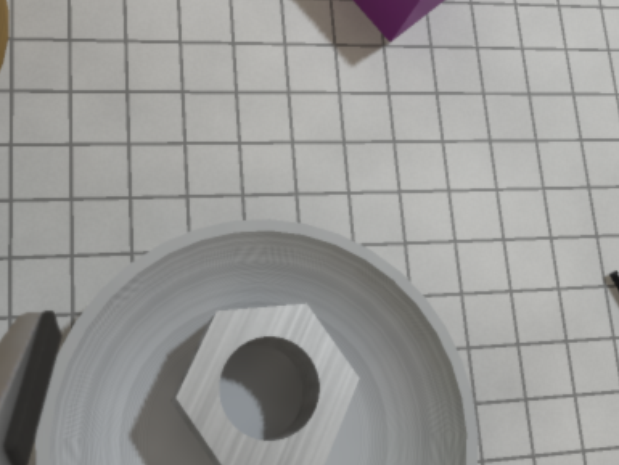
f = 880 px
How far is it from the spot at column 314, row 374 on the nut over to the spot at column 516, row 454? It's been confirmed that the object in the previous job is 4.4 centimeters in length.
6.9 centimeters.
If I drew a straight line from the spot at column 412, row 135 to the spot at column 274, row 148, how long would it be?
4.3 centimeters.
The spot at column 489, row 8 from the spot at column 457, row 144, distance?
4.9 centimeters.
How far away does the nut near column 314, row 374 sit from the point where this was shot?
21.8 centimeters.
